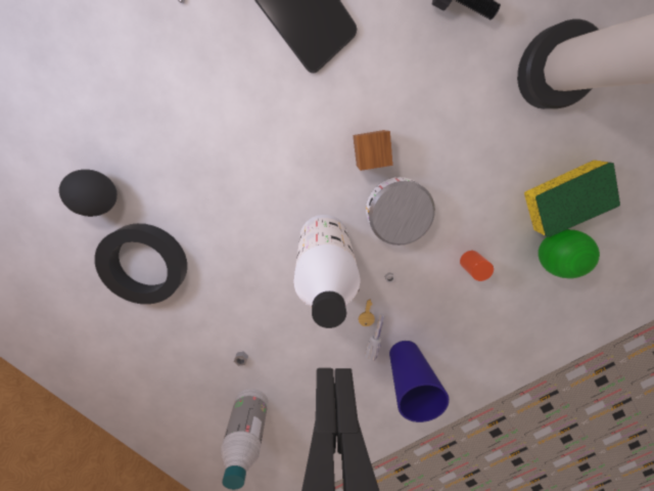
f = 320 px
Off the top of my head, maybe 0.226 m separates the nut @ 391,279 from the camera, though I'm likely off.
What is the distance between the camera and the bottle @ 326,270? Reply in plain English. Looks like 0.3 m.
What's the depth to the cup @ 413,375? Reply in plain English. It's about 0.437 m away.
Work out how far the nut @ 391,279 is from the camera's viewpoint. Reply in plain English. About 0.471 m from the camera.
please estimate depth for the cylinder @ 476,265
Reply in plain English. It's 0.429 m away.
